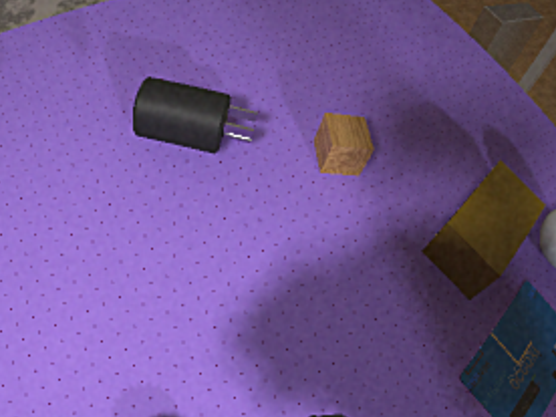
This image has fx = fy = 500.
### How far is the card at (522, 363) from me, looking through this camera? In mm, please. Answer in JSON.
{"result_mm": 247}

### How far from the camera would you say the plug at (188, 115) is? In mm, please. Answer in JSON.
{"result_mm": 248}

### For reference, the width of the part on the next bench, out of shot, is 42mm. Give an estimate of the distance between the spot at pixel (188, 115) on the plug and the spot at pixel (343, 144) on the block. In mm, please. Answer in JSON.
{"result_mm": 82}

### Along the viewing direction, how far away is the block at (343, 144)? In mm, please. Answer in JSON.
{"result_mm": 266}

